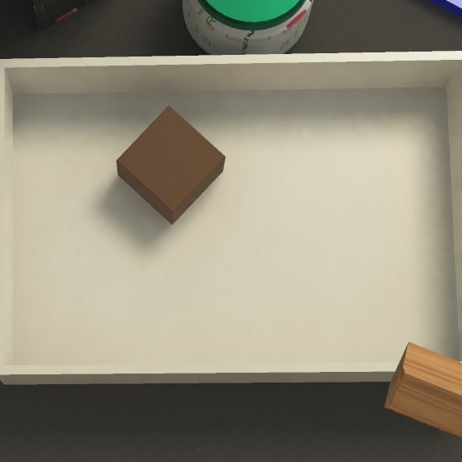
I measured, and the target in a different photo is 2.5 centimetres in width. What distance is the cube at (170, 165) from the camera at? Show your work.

Actual size ≈ 5.4 cm
Edge pixels: (140, 136), (201, 193)
Size in pixels = √((201 − 140)² + (193 − 136)²) = 83 px
Focal length ≈ 1860 px
Depth = focal length × actual size ÷ size in pixels = 1860 × 5.4 ÷ 83 = 121.0 cm
